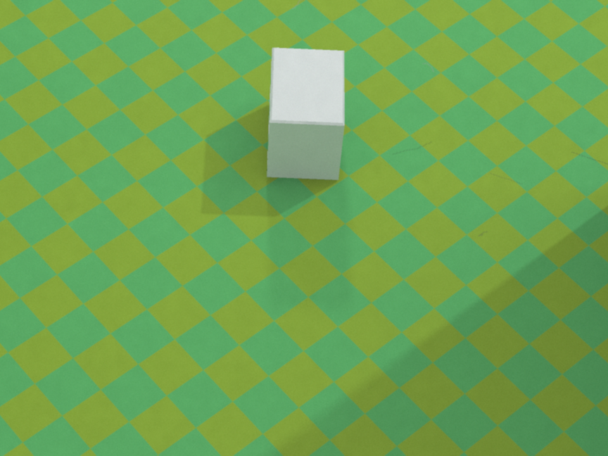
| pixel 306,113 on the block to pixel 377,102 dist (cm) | 6.9 |
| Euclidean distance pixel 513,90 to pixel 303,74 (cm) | 11.6 |
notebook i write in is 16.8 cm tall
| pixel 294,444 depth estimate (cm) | 62.2 |
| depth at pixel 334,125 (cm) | 67.1 |
